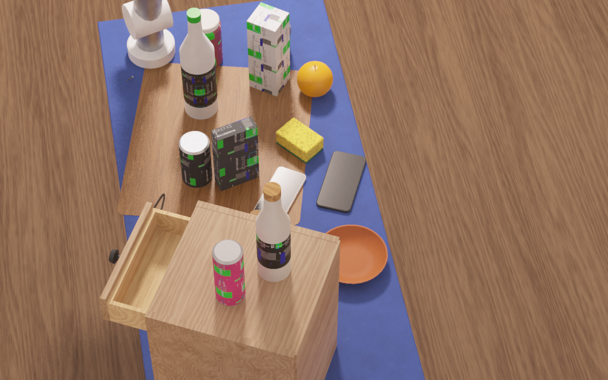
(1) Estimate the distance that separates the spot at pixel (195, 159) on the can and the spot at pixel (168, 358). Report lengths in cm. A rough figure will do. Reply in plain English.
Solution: Roughly 59 centimeters.
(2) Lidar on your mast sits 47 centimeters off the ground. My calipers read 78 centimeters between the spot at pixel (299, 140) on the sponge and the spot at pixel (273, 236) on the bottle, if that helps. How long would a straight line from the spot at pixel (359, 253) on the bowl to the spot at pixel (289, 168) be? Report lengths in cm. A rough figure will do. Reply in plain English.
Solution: I get 29 centimeters.
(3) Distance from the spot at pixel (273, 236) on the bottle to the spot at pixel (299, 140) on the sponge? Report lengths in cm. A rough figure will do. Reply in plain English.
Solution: According to the information above, 78 centimeters.
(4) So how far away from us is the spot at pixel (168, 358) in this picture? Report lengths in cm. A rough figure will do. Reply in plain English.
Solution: 279 centimeters.
